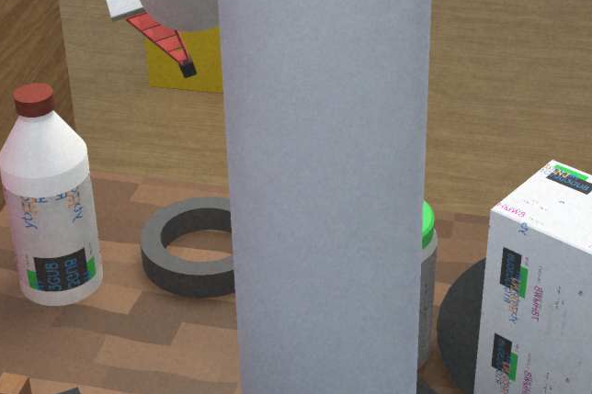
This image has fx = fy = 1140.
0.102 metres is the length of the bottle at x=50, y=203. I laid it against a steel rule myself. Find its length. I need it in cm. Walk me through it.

Physical size = 10.2 cm (your figure)
So the length is 10.2 cm.
